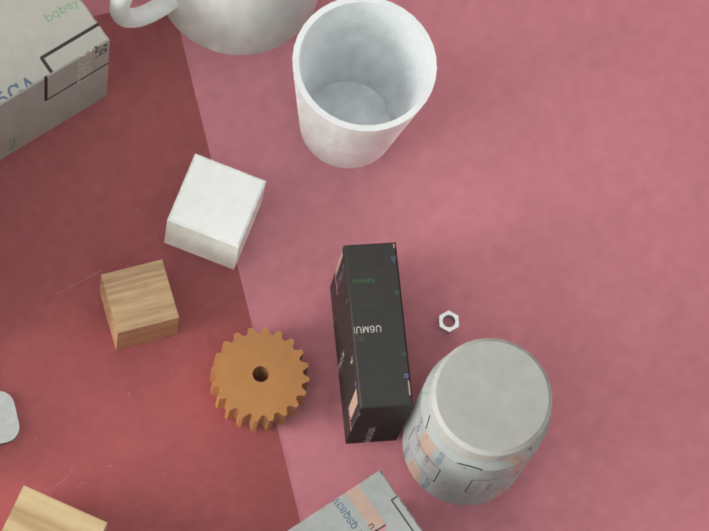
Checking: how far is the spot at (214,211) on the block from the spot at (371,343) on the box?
About 11 centimetres.
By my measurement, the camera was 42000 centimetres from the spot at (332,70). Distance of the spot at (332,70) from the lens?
That 42000 centimetres doesn't fit this picture. I'd estimate 141 centimetres.
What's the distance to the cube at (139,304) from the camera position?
About 135 centimetres.
